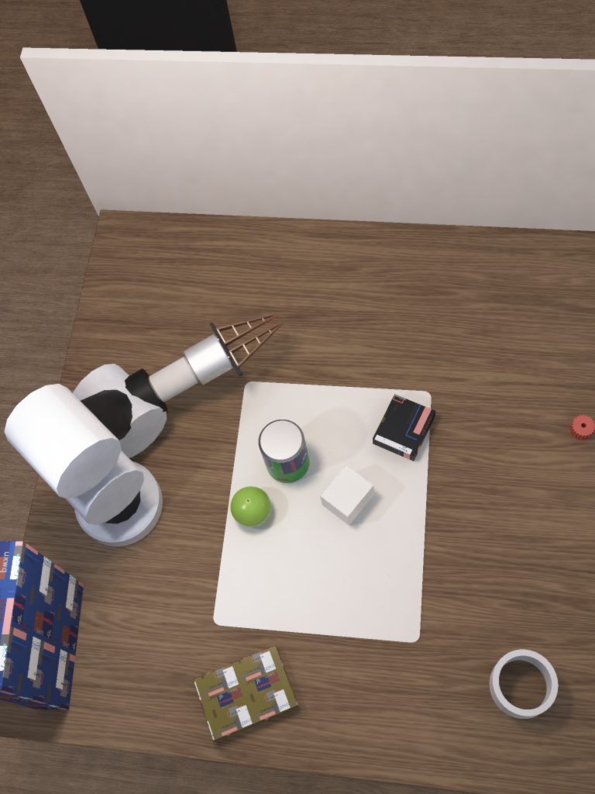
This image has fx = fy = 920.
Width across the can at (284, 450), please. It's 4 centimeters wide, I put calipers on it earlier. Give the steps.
Actual size = 4.0 cm (as stated)
There's nothing to calculate: the width is 4.0 cm.
